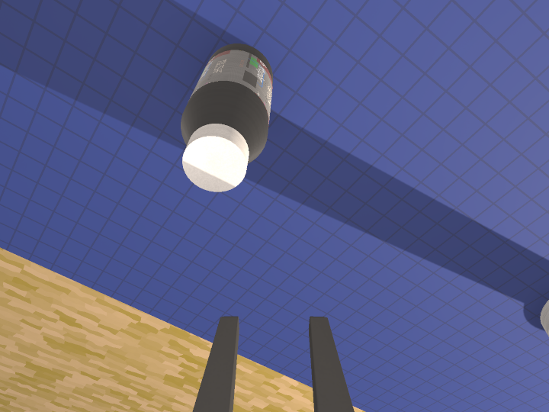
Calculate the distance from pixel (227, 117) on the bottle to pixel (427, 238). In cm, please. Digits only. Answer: 23.8
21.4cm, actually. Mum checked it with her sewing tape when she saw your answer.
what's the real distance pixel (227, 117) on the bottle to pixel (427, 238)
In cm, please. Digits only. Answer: 21.4
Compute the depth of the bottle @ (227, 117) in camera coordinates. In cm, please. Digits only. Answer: 18.6
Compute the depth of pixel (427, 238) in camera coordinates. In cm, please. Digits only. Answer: 33.6
